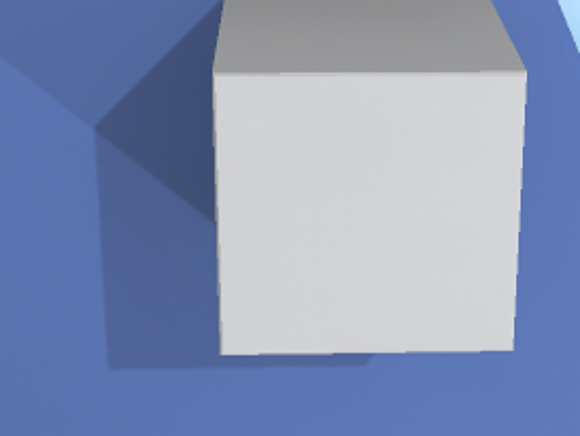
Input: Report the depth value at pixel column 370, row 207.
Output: 7.6 inches
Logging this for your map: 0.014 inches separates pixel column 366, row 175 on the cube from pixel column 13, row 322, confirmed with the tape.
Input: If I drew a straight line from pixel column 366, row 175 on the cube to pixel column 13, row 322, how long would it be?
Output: 0.014 inches can't be right. It looks like about 3.1 inches.
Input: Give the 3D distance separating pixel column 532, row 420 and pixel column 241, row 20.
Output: 3.5 inches
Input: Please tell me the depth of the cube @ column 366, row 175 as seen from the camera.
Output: 7.5 inches
